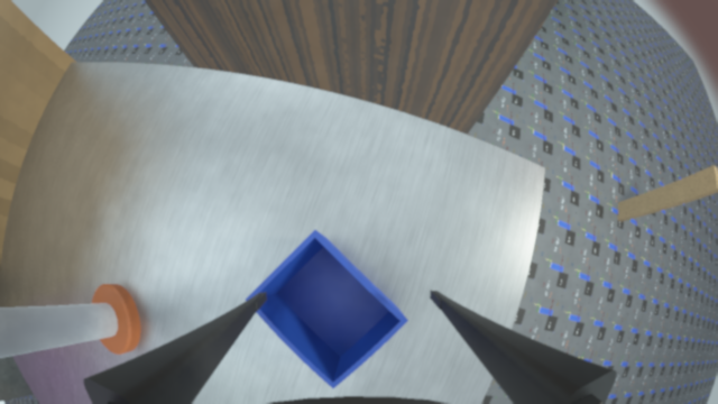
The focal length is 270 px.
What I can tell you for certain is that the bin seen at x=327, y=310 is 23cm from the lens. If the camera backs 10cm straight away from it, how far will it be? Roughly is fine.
33cm.

